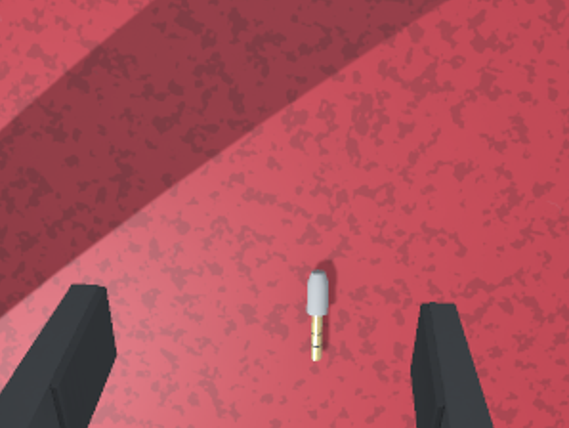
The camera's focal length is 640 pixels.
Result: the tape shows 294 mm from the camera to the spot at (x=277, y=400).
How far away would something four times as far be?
1176 mm.
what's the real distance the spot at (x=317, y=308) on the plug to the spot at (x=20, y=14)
172 mm.
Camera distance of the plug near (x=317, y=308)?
273 mm.
